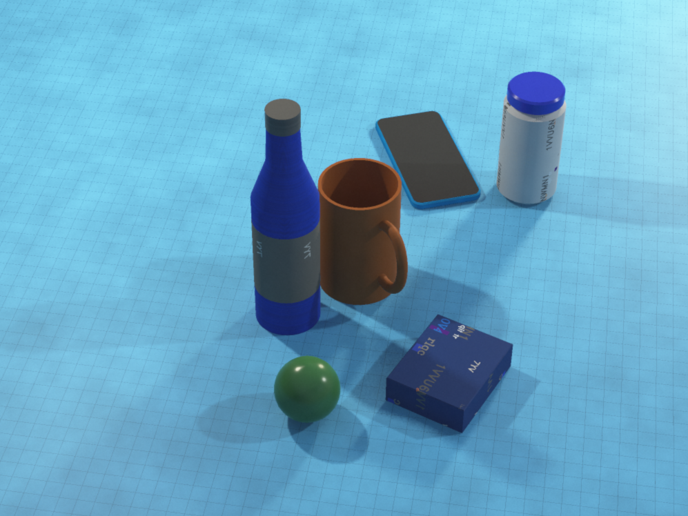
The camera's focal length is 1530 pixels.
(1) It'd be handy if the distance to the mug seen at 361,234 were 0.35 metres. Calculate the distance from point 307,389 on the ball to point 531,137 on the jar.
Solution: ~0.37 metres
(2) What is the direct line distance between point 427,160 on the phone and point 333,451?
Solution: ~0.4 metres
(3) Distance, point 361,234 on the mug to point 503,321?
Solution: ~0.16 metres
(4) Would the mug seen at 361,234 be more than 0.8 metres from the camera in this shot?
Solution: yes
